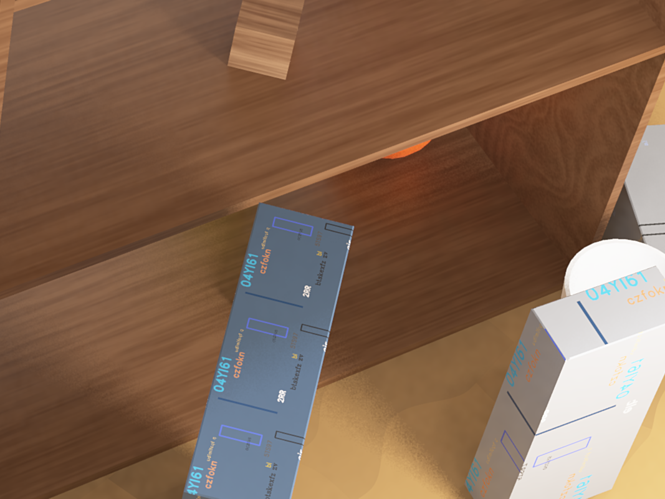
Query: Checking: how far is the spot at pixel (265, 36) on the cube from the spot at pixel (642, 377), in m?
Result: Straight line: 0.31 m.
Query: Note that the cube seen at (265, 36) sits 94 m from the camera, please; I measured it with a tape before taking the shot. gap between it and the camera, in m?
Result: 94 m can't be right. It looks like about 1.64 m.
